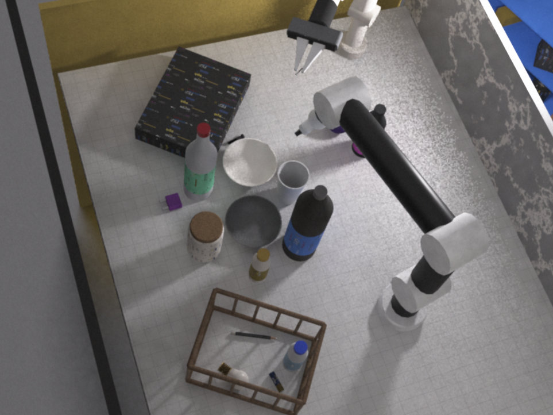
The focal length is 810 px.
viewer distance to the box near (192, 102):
7 feet.
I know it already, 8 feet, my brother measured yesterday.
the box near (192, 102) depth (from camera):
8 feet.
